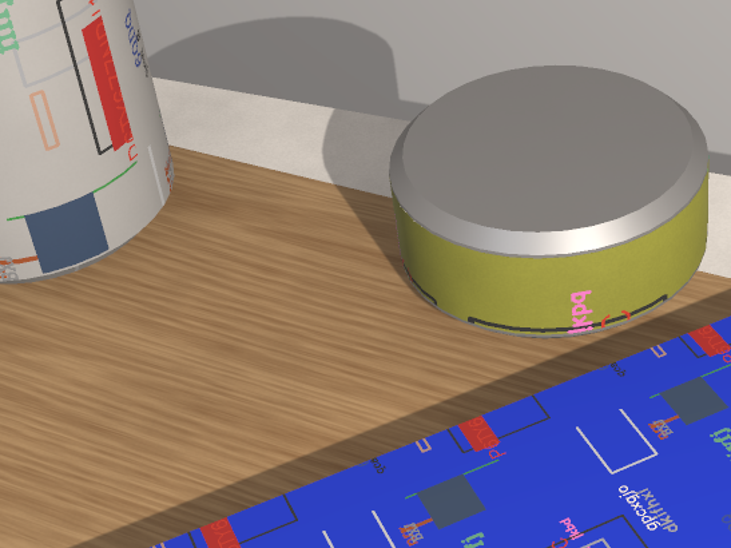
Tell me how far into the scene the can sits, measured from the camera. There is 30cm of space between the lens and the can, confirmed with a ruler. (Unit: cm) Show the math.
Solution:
Depth ≈ 30.0 cm (given)
Answer: 30.0 cm
